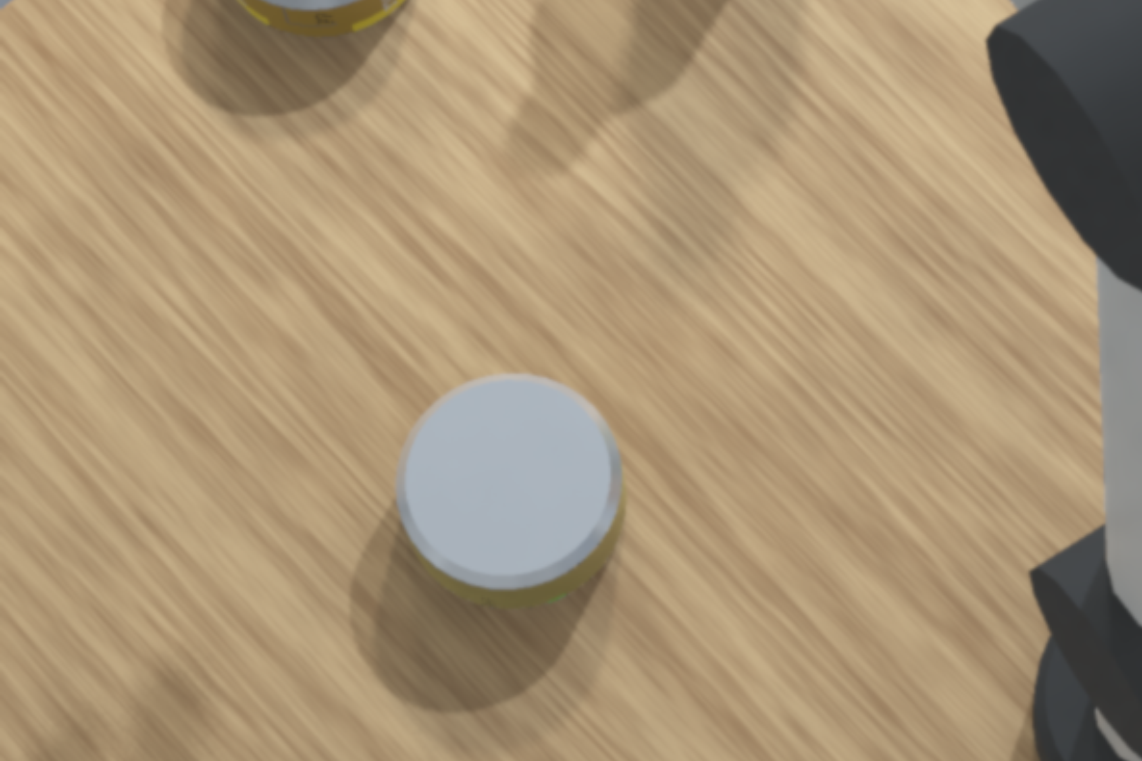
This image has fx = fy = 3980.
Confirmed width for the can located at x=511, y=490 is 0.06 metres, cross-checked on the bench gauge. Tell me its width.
0.06 metres.

